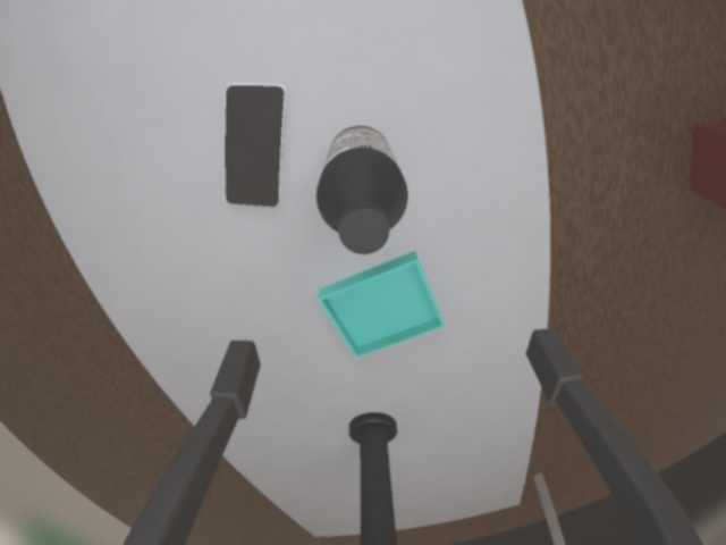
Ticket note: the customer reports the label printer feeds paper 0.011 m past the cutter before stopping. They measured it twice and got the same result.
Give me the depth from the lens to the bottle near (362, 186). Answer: 0.229 m from the camera.
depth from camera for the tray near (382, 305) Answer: The camera is 0.488 m from the tray near (382, 305).
